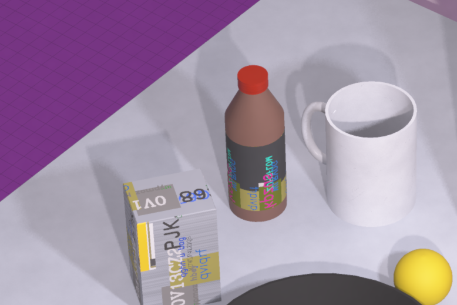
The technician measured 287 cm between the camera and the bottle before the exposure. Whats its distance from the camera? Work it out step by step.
Distance ≈ 287.0 cm, as given
There's nothing to calculate: the depth is 287.0 cm.
